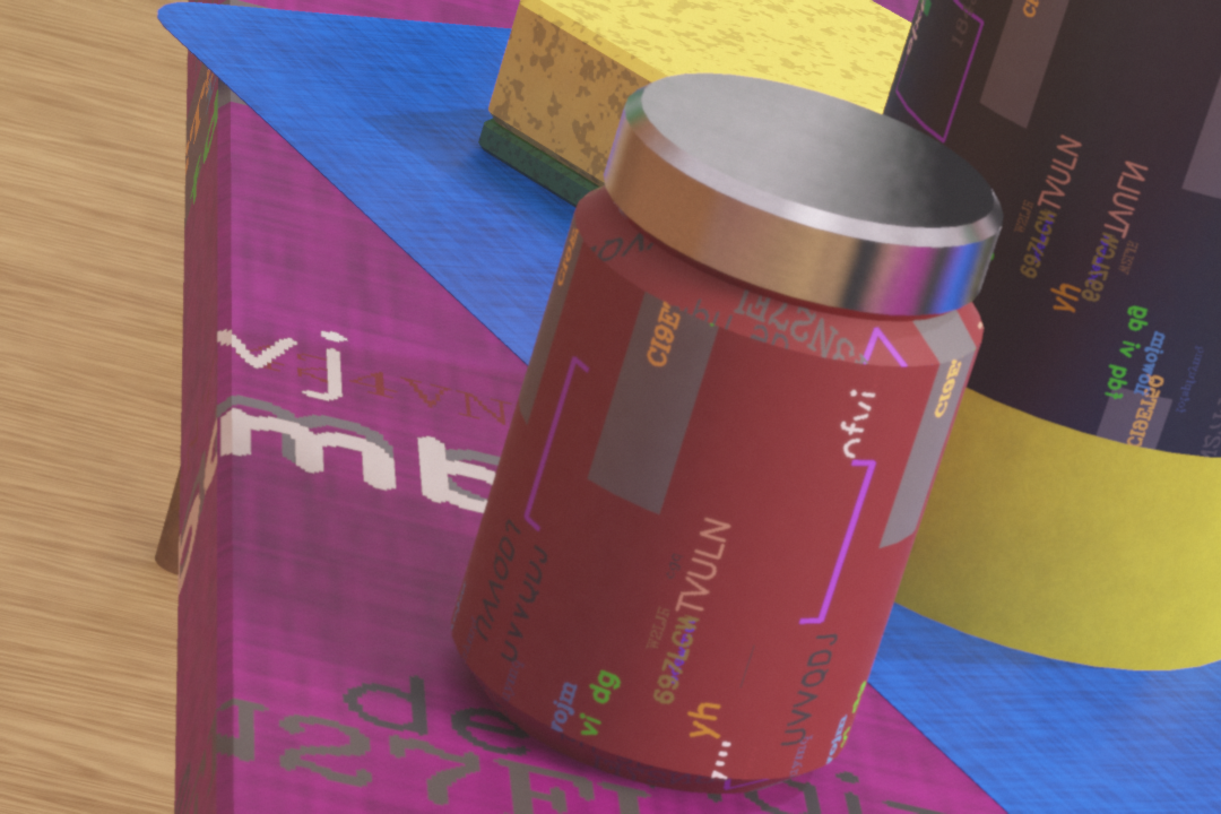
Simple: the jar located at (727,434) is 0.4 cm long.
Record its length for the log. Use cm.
I think there's been a mix-up: it looks like 10.8 cm, not 0.4 cm.

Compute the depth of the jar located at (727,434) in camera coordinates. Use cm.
roughly 78.5 cm

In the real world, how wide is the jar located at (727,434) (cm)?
roughly 6.3 cm

